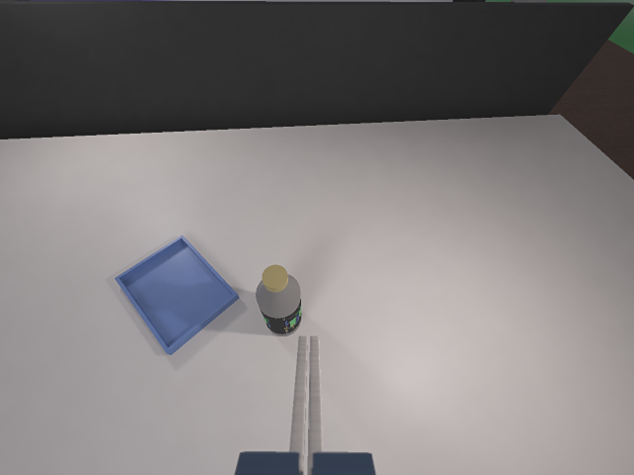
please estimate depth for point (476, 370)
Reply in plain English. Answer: The distance between the lens and point (476, 370) is 41 centimetres.
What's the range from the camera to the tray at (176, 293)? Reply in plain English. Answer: The tray at (176, 293) sits 45.8 centimetres from the camera.
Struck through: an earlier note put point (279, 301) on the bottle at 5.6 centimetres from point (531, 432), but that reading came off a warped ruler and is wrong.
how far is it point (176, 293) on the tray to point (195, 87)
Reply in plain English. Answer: The direct distance between point (176, 293) on the tray and point (195, 87) works out to 52.4 centimetres.
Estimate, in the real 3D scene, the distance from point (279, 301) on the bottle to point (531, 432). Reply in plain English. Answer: A string stretched from point (279, 301) on the bottle to point (531, 432) would measure 39.3 centimetres.
